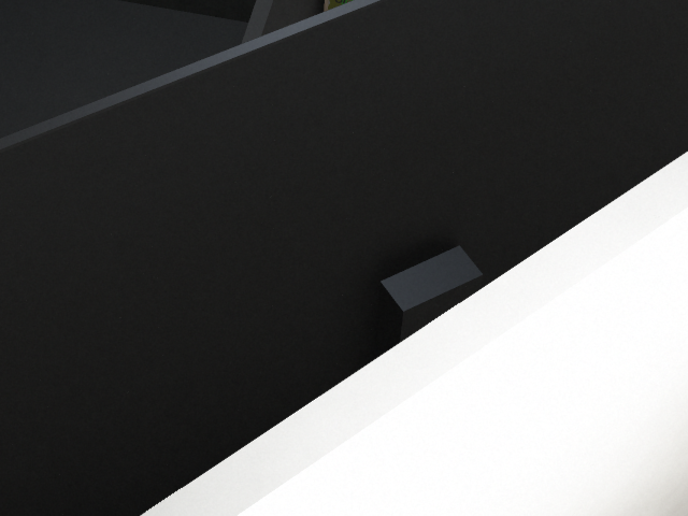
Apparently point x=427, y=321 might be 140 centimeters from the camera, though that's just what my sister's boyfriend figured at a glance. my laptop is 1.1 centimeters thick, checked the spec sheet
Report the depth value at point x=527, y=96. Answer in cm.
96.6
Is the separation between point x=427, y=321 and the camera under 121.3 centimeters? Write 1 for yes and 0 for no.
1
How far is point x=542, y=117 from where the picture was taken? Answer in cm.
99
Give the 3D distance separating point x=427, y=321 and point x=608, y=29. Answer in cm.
20.1
